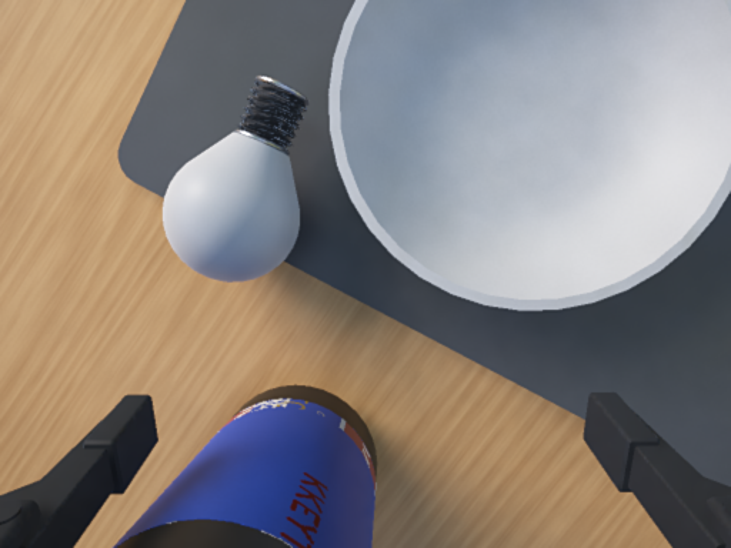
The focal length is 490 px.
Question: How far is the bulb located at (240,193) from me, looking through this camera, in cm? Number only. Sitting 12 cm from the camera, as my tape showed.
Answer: 12

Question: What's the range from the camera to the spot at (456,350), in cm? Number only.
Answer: 15.4

